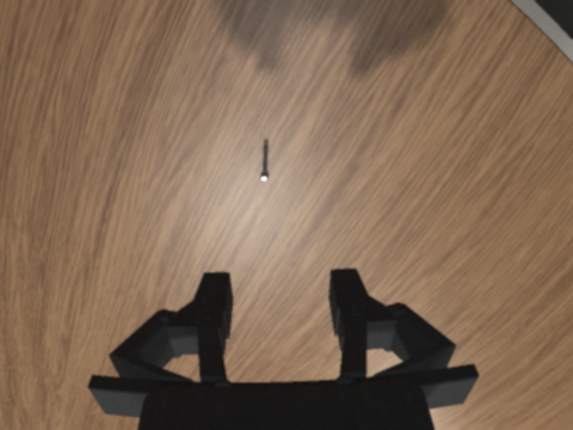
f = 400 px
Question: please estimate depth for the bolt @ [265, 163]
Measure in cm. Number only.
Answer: 25.2

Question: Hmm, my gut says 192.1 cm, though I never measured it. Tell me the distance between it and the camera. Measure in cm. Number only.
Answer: 25.2

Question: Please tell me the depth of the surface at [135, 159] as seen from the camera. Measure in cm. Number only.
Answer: 25.6

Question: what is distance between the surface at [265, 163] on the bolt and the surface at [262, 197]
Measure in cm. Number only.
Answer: 2.8

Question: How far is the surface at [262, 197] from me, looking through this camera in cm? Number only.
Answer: 27

